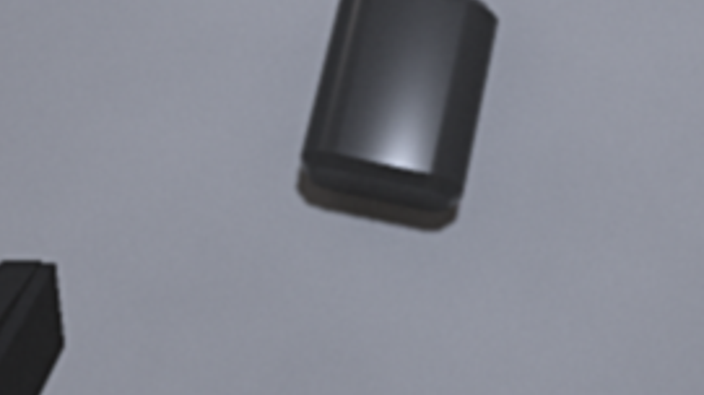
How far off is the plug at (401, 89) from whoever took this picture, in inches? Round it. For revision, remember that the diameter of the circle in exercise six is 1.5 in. 9
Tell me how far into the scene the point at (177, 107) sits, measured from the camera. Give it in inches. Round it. 10
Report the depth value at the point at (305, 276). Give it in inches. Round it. 10
